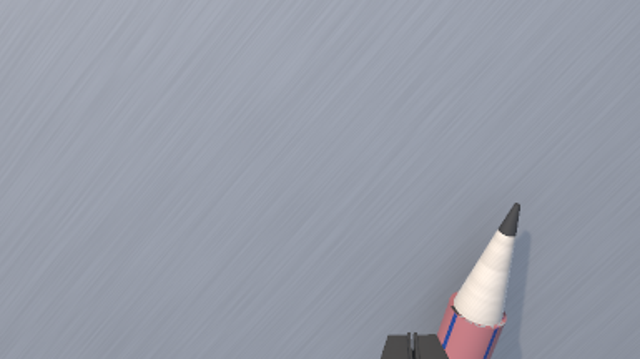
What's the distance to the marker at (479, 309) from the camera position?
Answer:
Around 18.6 centimeters
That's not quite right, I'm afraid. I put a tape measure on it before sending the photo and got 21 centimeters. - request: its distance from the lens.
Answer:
21 centimeters
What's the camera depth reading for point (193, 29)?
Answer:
Around 17.2 centimeters
